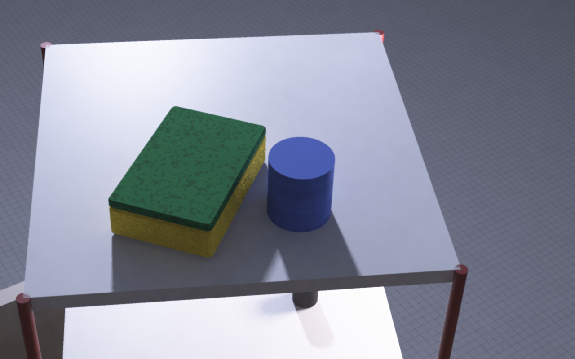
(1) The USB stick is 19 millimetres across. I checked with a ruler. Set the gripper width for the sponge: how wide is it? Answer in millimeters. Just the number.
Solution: 73
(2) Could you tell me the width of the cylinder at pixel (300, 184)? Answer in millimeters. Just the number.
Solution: 40
